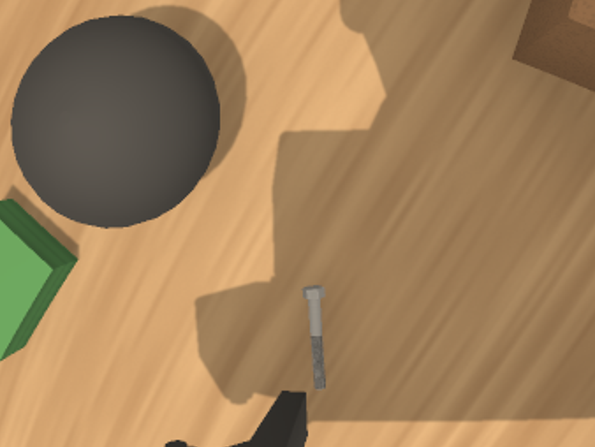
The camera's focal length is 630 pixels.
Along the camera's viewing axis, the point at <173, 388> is 16 cm out.
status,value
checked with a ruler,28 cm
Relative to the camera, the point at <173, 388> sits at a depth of 28 cm.
